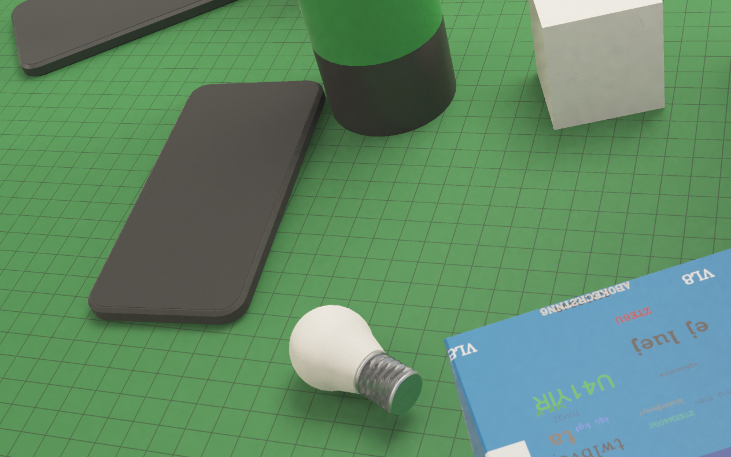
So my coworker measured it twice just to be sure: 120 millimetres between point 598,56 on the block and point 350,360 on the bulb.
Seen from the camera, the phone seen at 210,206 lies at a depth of 324 millimetres.
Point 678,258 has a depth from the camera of 278 millimetres.
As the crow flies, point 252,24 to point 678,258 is 198 millimetres.
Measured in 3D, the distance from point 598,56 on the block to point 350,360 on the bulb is 120 millimetres.
